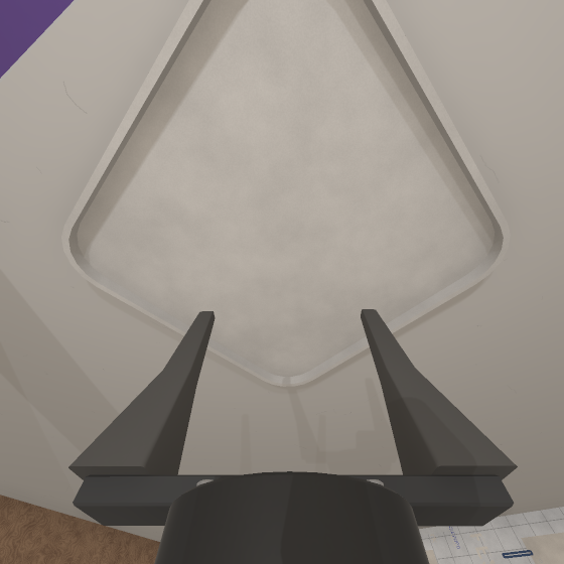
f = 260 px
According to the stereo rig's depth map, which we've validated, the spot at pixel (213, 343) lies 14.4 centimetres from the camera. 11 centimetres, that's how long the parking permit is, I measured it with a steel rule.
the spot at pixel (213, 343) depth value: 14.4 centimetres.
